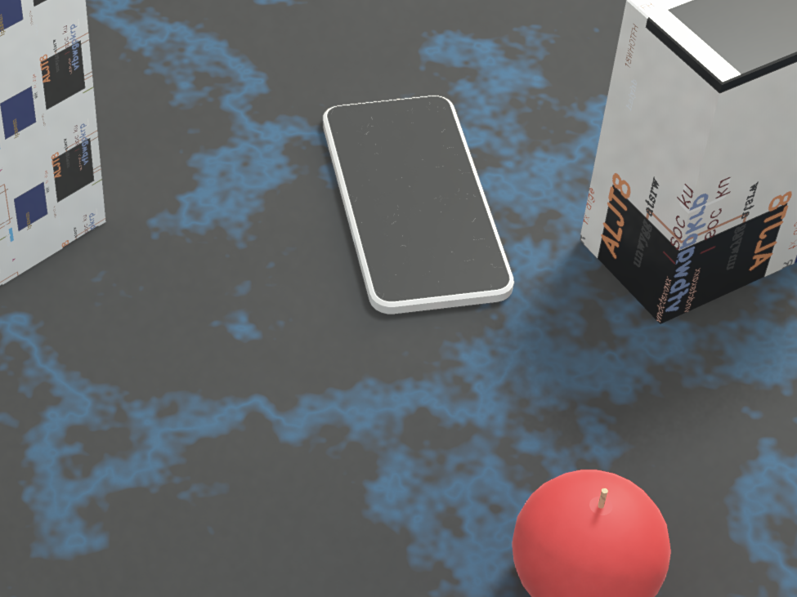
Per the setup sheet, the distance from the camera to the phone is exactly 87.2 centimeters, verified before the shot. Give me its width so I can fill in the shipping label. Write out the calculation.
Depth = 87.2 cm (your figure)
Edges: (348, 222), (481, 186)
Size in the image = sqrt((481 - 348)**2 + (222 - 186)**2) = 138 px
Focal length ~ 1740 px
True size = depth * size in the image / focal length = 87.2 * 138 / 1740 = 6.9 cm
